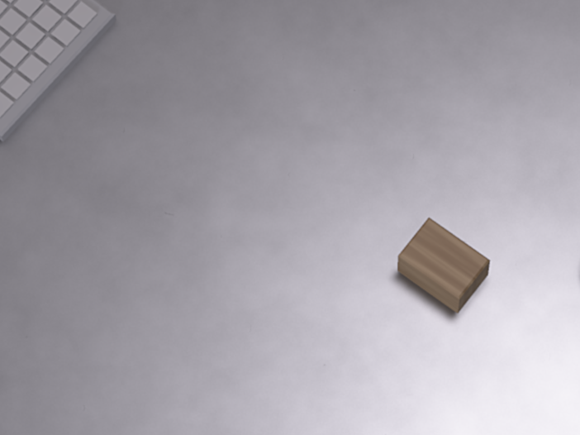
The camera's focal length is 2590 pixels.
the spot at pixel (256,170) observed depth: 1.94 metres
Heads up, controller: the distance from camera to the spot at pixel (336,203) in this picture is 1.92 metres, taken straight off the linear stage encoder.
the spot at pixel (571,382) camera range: 1.87 metres
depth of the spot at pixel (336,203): 1.92 metres
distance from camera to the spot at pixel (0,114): 1.93 metres
